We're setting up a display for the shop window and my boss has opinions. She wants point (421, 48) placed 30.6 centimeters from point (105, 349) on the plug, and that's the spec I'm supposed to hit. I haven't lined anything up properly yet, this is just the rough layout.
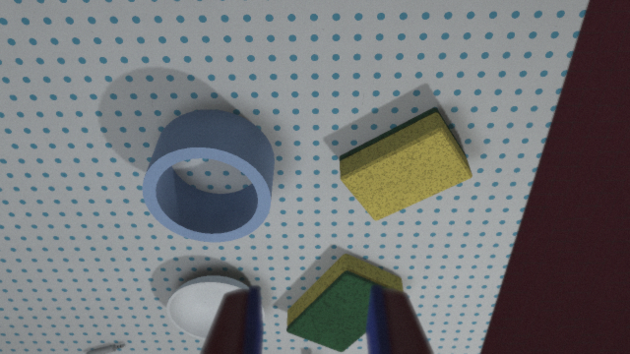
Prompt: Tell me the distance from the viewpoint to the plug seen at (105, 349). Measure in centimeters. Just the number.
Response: 62.2

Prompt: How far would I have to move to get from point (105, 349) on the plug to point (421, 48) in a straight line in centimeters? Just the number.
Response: 47.6

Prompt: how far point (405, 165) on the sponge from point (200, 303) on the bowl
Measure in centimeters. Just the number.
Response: 27.5

